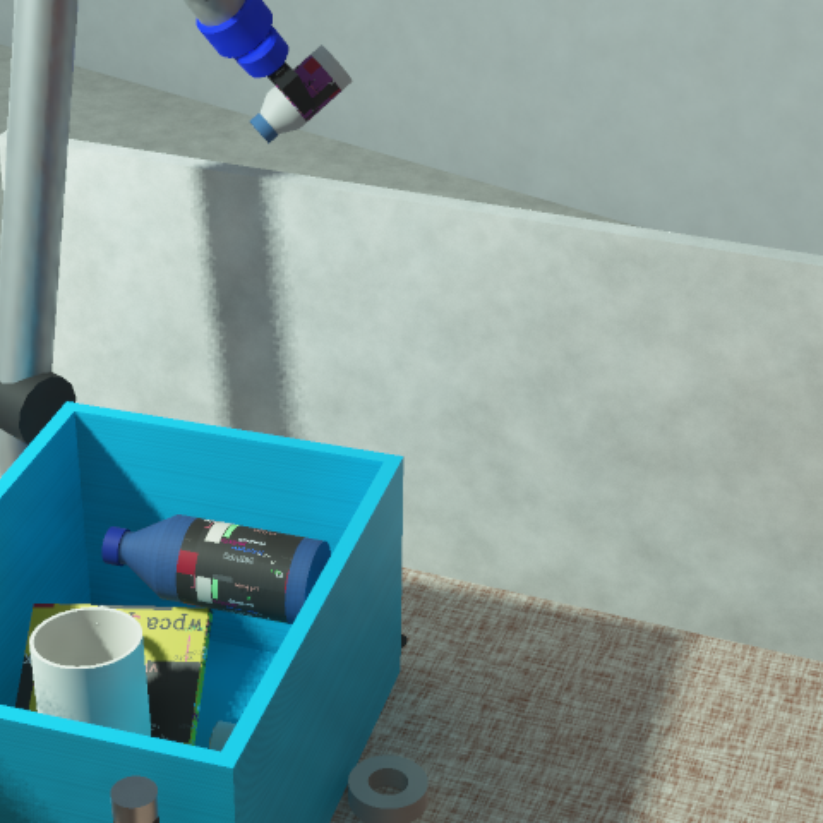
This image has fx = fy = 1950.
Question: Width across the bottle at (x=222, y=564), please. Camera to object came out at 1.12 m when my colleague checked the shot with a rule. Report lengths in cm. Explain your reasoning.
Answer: Depth = 112.0 cm (as stated)
Edges: (206, 606), (221, 522)
Span in the image = √((221 - 206)² + (606 - 522)²) = 85 px
Physical span = depth × span in the image / focal length = 112.0 × 85 / 1950 = 4.9 cm
